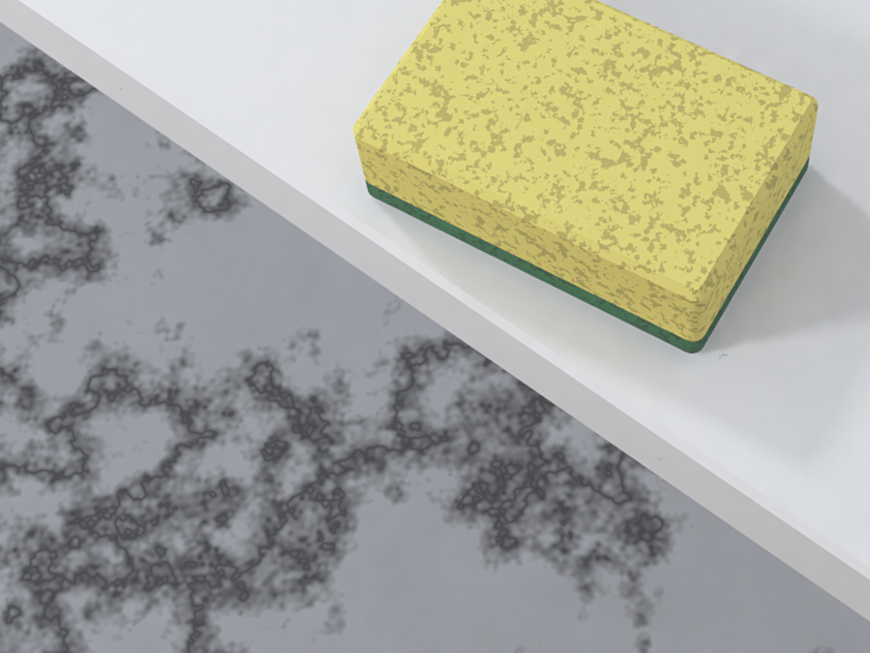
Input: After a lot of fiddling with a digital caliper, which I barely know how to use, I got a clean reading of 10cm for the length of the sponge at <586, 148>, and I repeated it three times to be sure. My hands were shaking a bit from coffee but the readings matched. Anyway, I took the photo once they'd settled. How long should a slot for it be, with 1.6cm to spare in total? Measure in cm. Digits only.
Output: 11.6
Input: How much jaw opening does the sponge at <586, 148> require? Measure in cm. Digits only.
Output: 6.9
